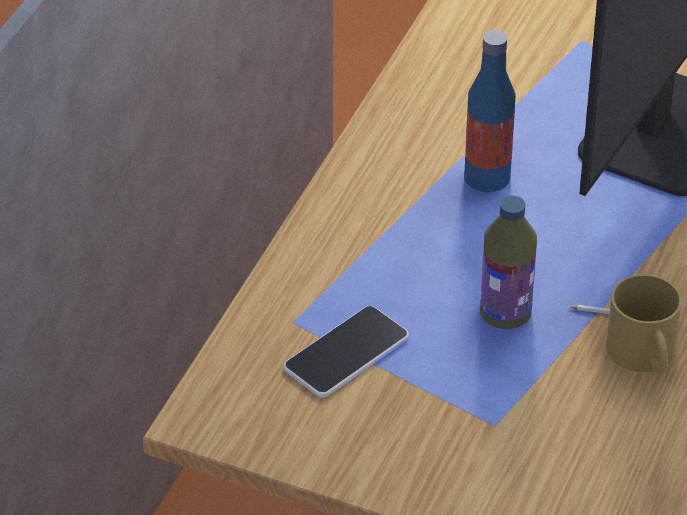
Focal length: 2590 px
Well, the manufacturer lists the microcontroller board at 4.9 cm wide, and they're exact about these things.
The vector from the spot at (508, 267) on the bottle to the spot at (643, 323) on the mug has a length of 17 cm.
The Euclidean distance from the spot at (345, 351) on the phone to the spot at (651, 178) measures 50 cm.
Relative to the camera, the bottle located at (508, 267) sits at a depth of 308 cm.
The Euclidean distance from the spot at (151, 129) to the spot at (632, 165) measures 63 cm.
